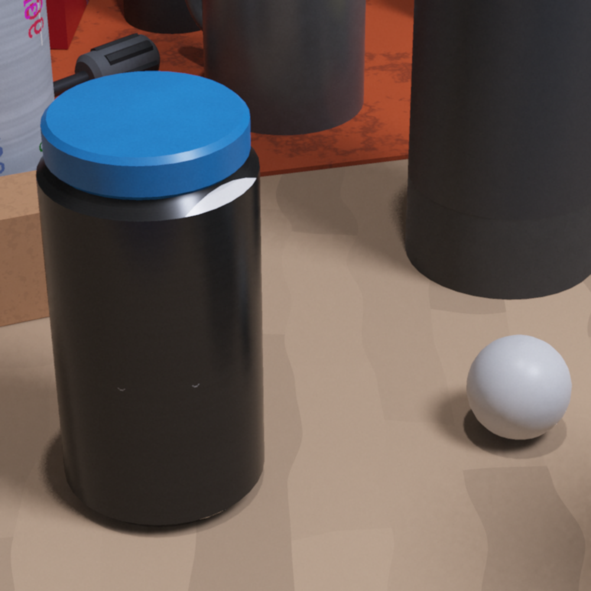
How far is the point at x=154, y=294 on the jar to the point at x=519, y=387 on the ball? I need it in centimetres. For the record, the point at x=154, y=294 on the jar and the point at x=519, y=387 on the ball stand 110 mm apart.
11
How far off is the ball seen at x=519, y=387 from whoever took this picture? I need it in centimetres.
43.7
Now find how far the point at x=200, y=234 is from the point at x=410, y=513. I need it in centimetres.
10.1
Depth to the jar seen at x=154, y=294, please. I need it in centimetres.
38.1
